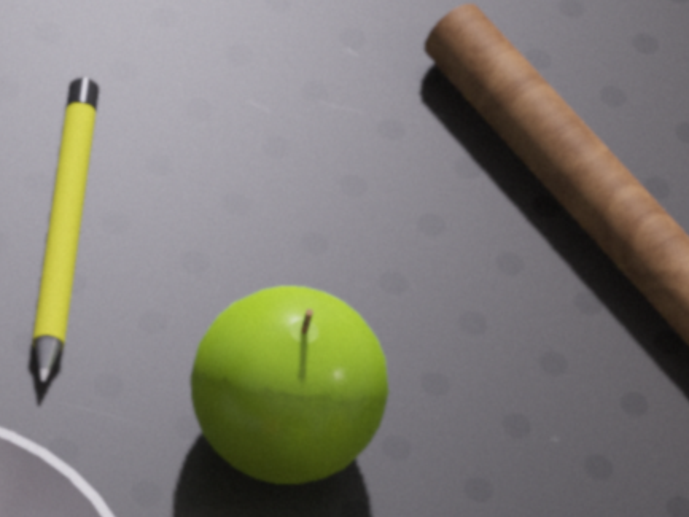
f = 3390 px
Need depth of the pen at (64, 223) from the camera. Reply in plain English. Along the camera's viewing axis, the pen at (64, 223) is 1126 mm out.
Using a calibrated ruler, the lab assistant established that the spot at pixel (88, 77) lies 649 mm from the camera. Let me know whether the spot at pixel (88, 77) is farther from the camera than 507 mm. yes
